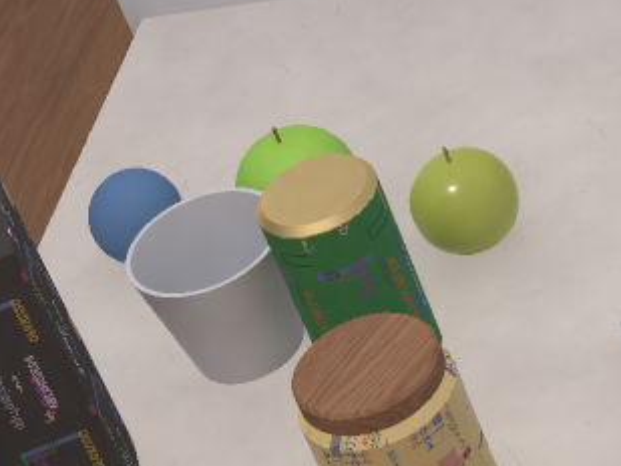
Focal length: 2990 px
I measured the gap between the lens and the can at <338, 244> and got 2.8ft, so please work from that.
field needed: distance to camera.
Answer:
2.8ft
